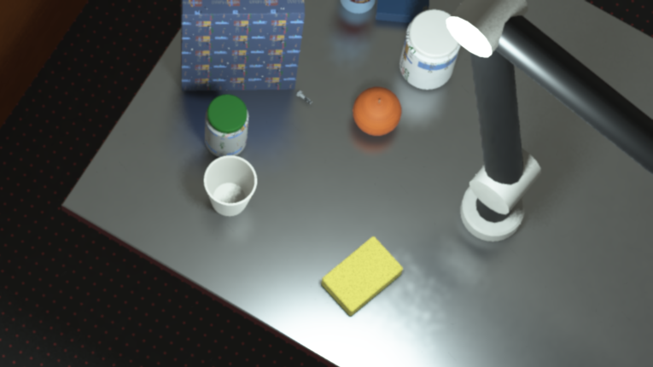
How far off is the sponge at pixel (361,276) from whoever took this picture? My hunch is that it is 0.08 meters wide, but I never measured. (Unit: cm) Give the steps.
Actual size ≈ 7.6 cm
Opposite edges: (346, 257), (376, 294)
Size in pixels = √((376 − 346)² + (294 − 257)²) = 48 px
Focal length ≈ 2260 px
Depth = focal length × actual size ÷ size in pixels = 2260 × 7.6 ÷ 48 = 357.8 cm
